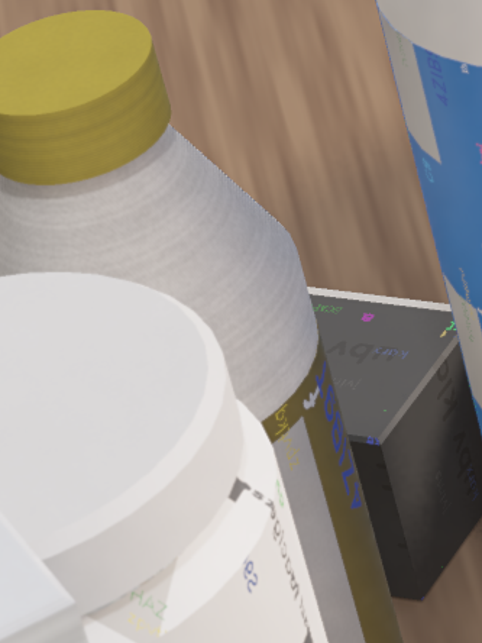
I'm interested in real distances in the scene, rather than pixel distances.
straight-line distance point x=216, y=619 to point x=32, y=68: 11.8 cm
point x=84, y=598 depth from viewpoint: 53.6 cm
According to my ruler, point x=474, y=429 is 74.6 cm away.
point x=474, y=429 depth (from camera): 74.6 cm
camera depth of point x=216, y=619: 54.7 cm
